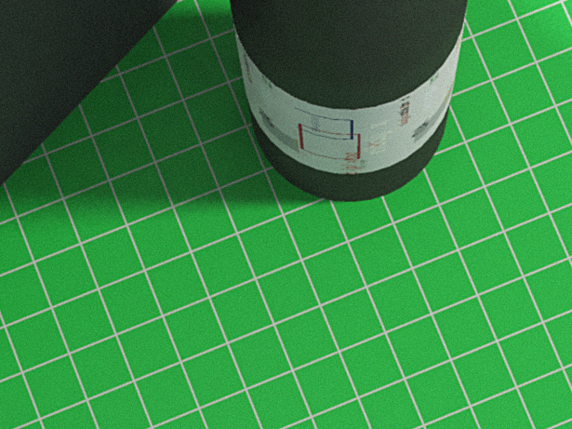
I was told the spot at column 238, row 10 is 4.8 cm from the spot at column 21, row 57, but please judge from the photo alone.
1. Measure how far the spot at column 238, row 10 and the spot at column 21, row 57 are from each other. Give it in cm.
Around 8.7 cm.
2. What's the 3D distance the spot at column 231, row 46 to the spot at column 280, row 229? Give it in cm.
About 5.9 cm, straight-line.
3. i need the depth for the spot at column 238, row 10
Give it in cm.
Roughly 55.1 cm from the viewpoint.
